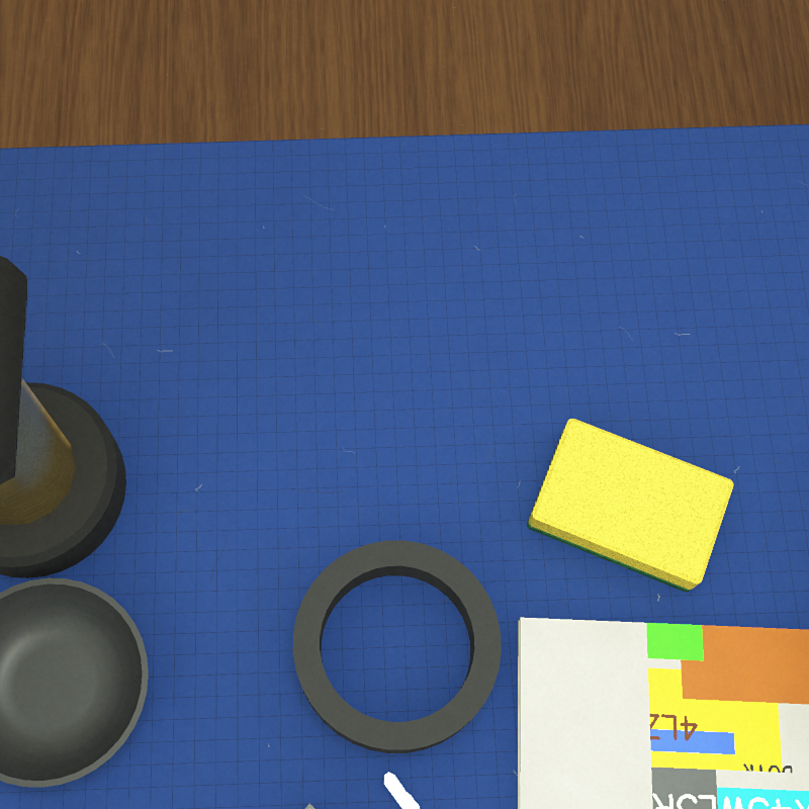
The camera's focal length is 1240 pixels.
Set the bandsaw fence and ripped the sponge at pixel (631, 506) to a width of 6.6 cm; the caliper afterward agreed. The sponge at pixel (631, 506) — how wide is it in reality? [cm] 6.6 cm.
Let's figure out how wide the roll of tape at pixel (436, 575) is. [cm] Approx. 10.9 cm.
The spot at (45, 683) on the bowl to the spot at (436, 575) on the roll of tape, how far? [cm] Approx. 21.8 cm.
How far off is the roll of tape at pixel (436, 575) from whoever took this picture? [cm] Approx. 66 cm.
